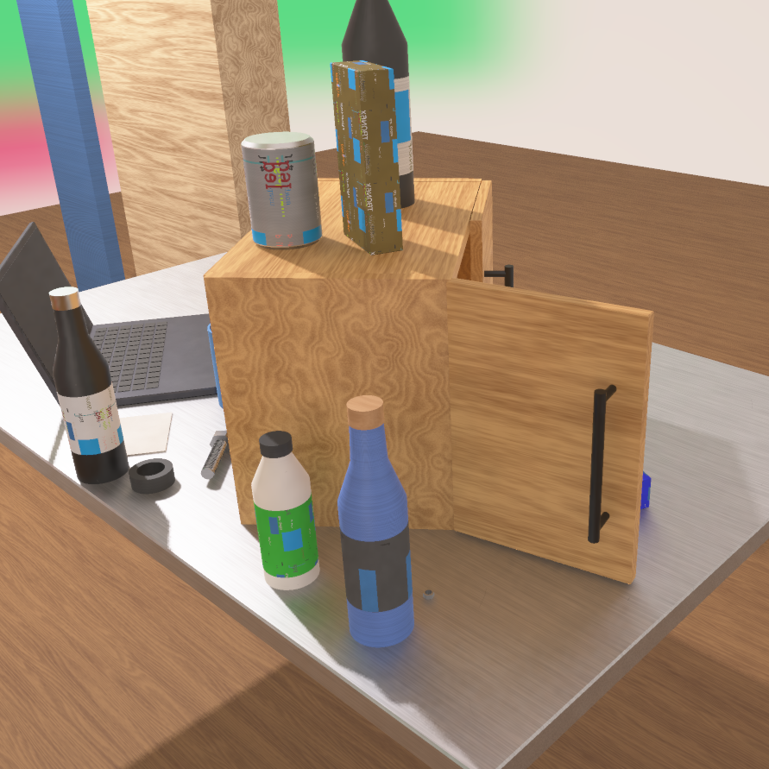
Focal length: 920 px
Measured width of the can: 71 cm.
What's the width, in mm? 71 cm can't be right. It looks like about 71 mm.
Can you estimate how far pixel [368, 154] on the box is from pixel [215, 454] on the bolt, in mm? 429 mm
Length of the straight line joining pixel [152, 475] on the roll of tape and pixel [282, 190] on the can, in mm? 377 mm
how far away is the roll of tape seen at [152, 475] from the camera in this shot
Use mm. 1066 mm
